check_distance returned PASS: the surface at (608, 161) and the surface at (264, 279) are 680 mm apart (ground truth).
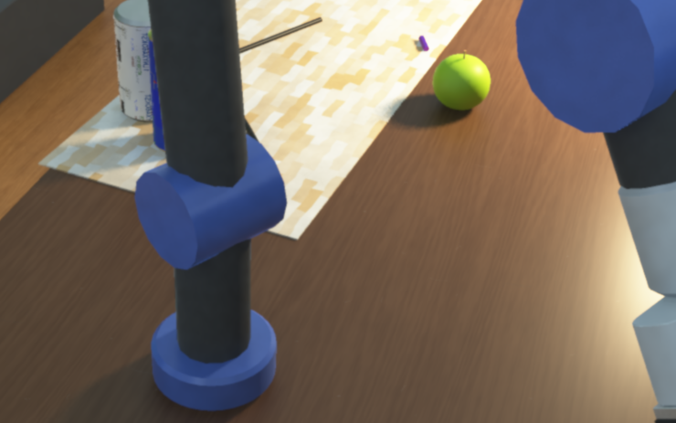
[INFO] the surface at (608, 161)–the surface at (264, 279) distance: 680 mm
